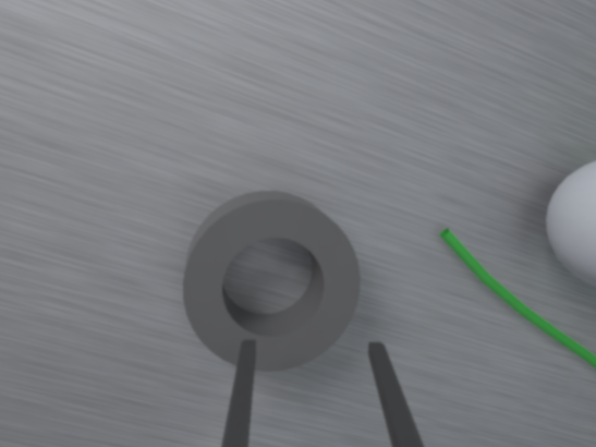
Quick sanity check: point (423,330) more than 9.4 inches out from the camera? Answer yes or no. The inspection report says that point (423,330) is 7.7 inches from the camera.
No.
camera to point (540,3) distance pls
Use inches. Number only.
7
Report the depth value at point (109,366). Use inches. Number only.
7
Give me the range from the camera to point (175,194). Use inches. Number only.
6.7
